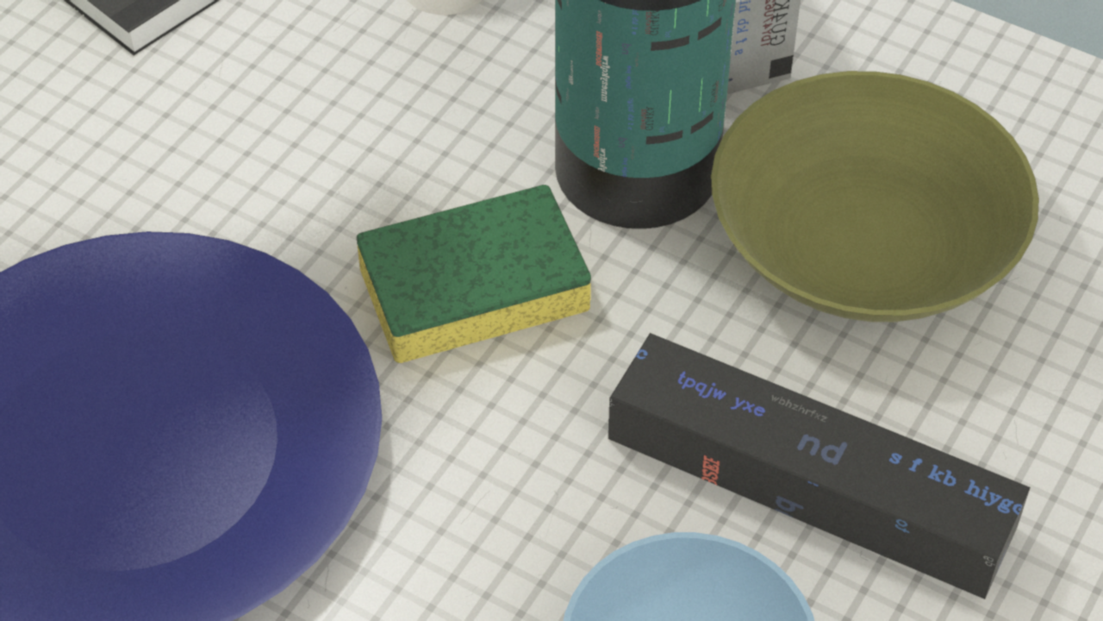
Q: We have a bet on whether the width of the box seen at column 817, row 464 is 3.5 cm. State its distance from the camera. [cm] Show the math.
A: Physical size ≈ 5.4 cm
Endpoints: (790, 516), (836, 408)
Size in the image = sqrt((836 - 790)^2 + (516 - 408)^2) = 117 px
Focal length ≈ 2060 px
Distance from the camera = focal length * physical size / size in the image = 2060 * 5.4 / 117 = 95.1 cm
